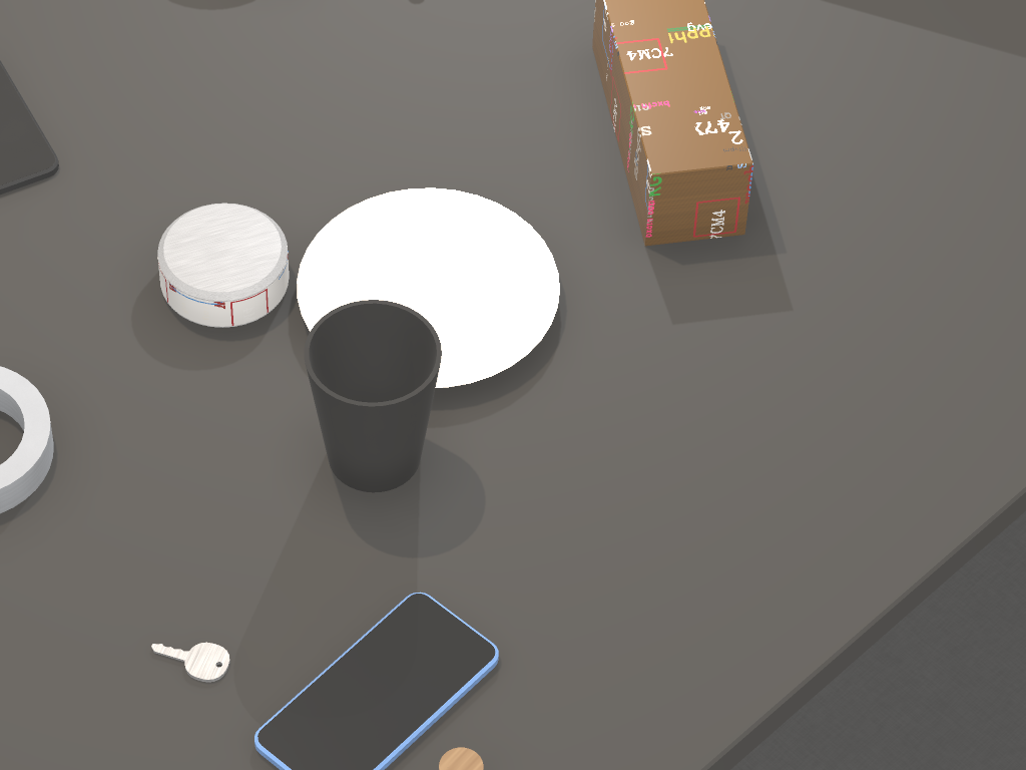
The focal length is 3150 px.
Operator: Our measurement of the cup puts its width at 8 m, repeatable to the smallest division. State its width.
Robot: Roughly 8 centimetres. The 8 m figure must have the wrong number or unit.
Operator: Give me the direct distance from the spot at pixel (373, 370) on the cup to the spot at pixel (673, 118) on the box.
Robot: Roughly 28 centimetres.
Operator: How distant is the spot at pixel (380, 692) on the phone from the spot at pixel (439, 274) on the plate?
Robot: It's about 33 centimetres.
